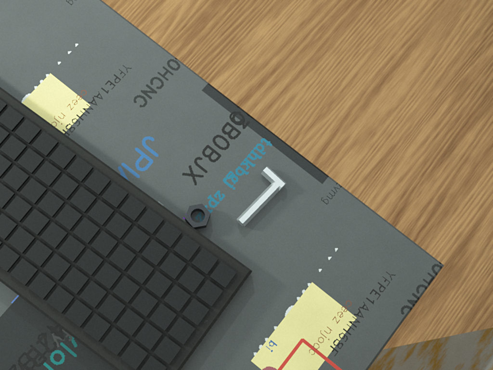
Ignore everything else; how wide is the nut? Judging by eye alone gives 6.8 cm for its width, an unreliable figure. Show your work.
Distance from the camera: about 64.4 cm
Edge pixels: (187, 212), (208, 220)
Span in the image = sqrt((208 - 187)^2 + (220 - 212)^2) = 22 px
Focal length: about 750 px
Physical span = distance from the camera * span in the image / focal length = 64.4 * 22 / 750 = 1.9 cm
